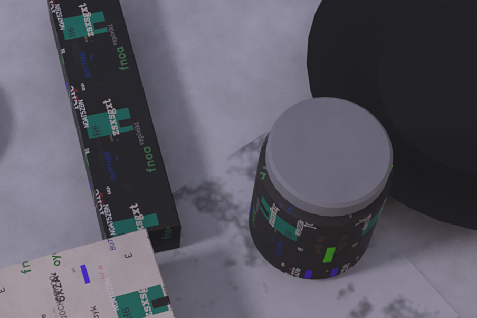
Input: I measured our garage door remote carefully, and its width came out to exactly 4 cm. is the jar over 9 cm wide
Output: No
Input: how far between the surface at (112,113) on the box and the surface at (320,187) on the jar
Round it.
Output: 16 cm
